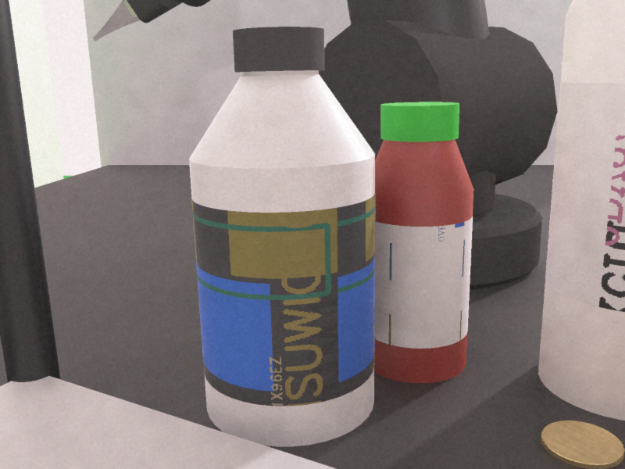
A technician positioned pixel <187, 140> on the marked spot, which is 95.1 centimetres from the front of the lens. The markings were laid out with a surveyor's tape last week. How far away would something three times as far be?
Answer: 285.3 centimetres
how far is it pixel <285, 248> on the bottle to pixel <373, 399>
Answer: Approx. 8.3 centimetres
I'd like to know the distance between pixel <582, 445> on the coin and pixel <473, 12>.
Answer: Approx. 27.4 centimetres
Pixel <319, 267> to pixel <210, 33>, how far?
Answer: Approx. 77.4 centimetres
